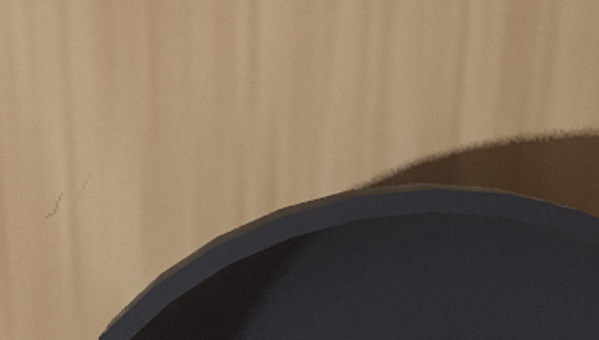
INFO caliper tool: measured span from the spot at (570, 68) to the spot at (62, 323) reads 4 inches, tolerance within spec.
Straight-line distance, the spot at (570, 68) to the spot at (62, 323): 4 inches.
